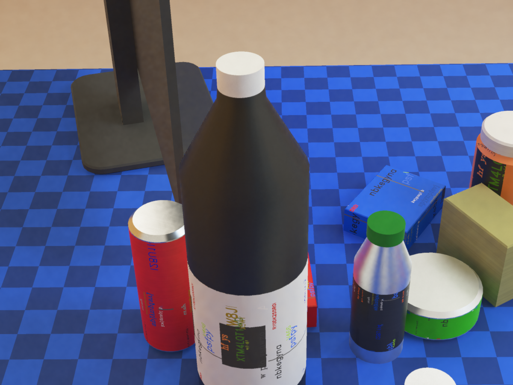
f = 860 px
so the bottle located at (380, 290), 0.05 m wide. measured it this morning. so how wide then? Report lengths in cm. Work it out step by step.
Actual size = 5.0 cm, as given
There's nothing to calculate: the width is 5.0 cm.
